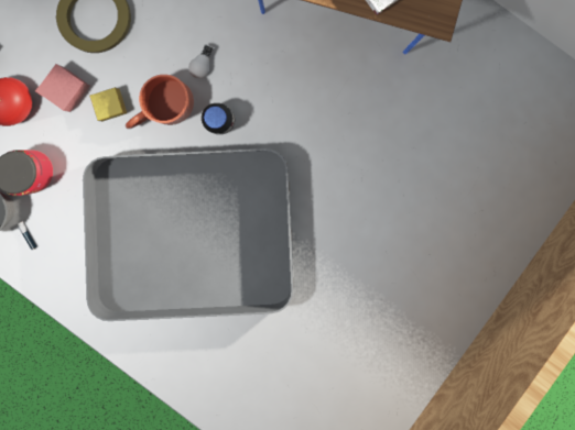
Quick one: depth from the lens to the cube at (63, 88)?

Estimated at 147 centimetres.

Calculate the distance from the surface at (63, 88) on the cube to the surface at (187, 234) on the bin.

Around 28 centimetres, point to point.

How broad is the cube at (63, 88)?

Something like 6 centimetres.

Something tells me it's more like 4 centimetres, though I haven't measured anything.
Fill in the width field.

Just about 6 centimetres.

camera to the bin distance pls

Approximately 151 centimetres.

